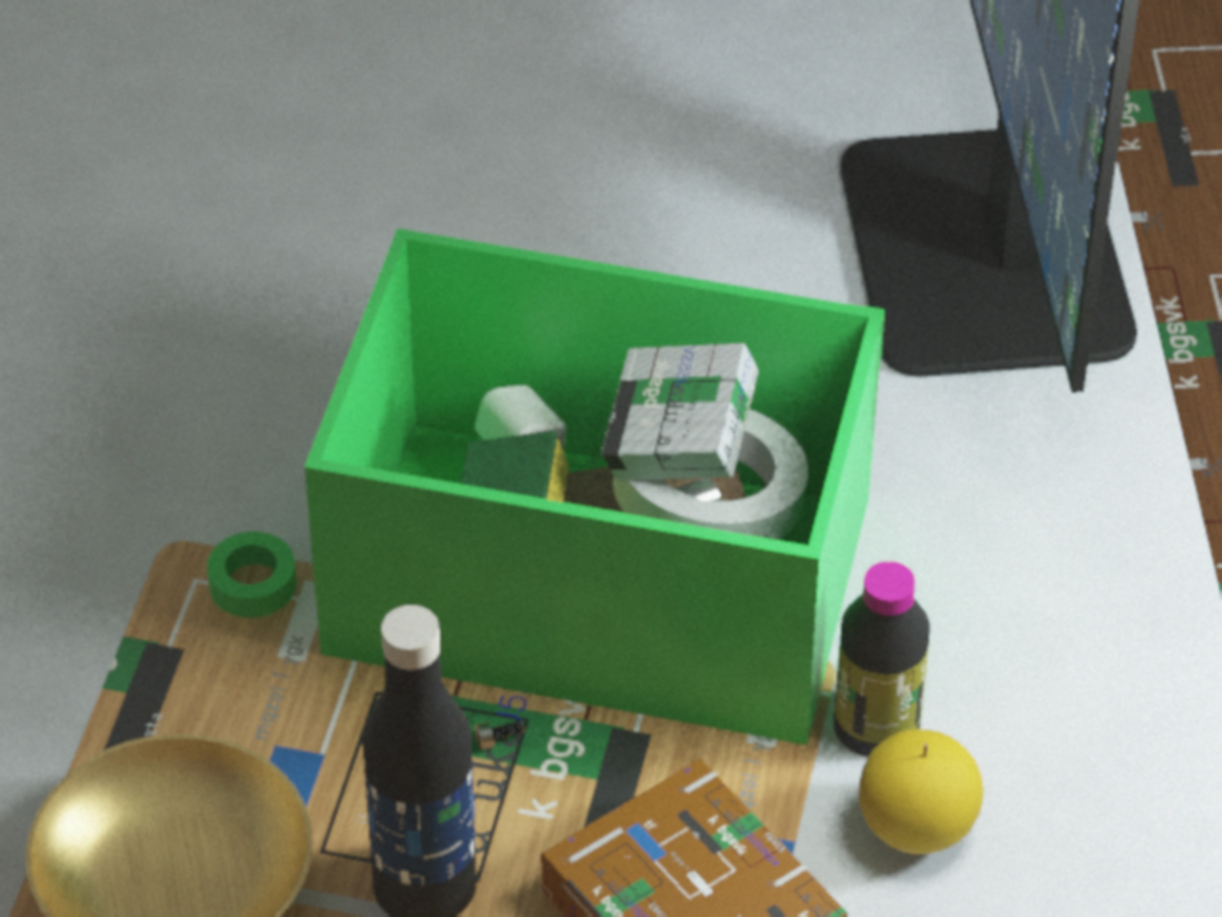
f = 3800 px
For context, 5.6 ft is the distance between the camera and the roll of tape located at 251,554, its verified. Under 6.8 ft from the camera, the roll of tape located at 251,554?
Yes.
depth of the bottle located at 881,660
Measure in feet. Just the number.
5.2
